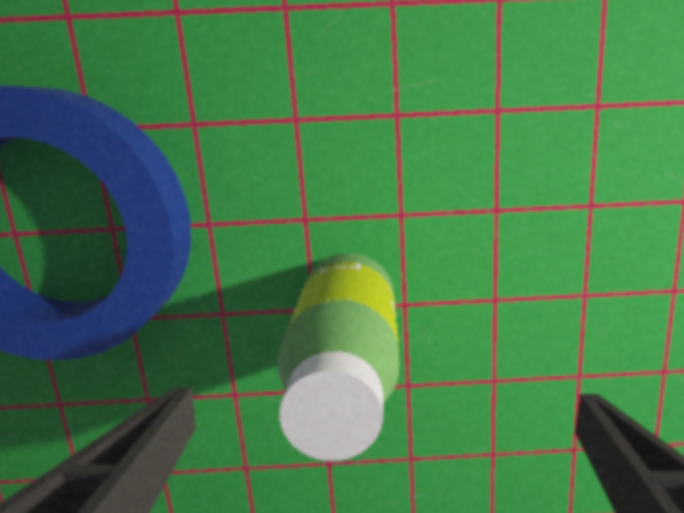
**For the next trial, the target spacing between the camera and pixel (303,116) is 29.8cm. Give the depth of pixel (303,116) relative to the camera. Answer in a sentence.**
The z-distance from the camera to pixel (303,116) is 24.6cm.

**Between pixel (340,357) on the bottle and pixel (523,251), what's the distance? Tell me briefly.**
Straight-line distance, pixel (340,357) on the bottle to pixel (523,251): 12.5cm.

